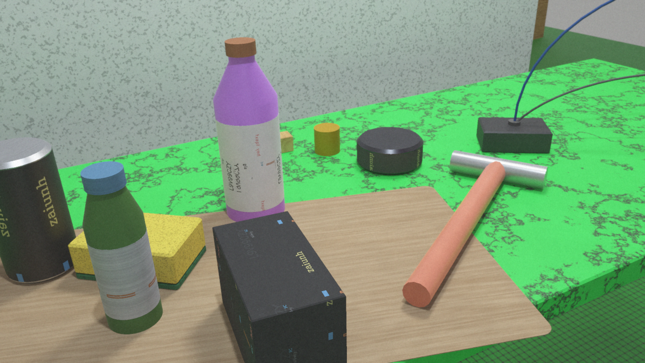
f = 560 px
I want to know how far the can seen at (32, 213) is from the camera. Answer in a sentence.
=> Along the camera's viewing axis, the can seen at (32, 213) is 48.3 centimeters out.
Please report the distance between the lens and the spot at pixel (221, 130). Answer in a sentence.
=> The scene depth at the spot at pixel (221, 130) is 55.9 centimeters.
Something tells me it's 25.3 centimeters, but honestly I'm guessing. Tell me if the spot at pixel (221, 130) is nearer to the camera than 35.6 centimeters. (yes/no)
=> no
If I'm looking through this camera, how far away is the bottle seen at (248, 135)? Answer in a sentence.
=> The bottle seen at (248, 135) sits 55.2 centimeters from the camera.
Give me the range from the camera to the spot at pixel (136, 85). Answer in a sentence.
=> The spot at pixel (136, 85) has a depth from the camera of 92 centimeters.
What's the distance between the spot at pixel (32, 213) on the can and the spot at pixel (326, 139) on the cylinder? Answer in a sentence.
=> A straight line from the spot at pixel (32, 213) on the can to the spot at pixel (326, 139) on the cylinder would be 37.5 centimeters long.
